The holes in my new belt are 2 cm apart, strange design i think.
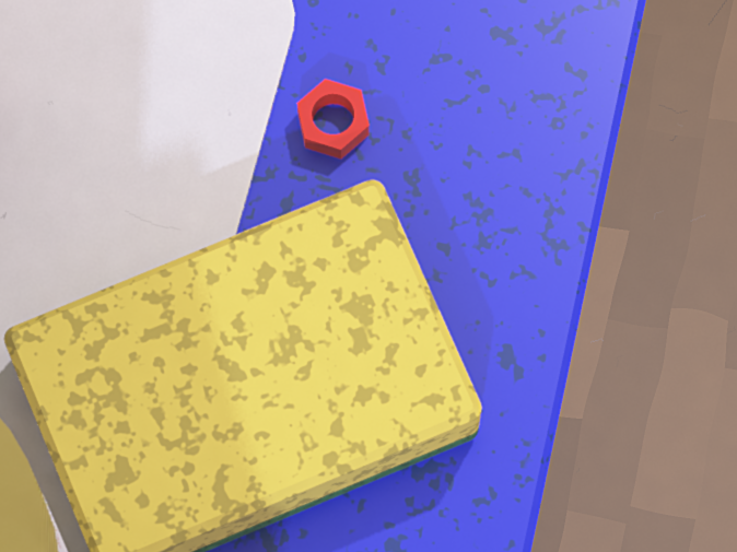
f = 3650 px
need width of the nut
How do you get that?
Distance from the camera ≈ 89.0 cm
Opposite edges: (301, 125), (365, 111)
Size in pixels = √((365 - 301)² + (125 - 111)²) = 66 px
Real size = distance from the camera × size in pixels / focal length = 89.0 × 66 / 3650 = 1.6 cm
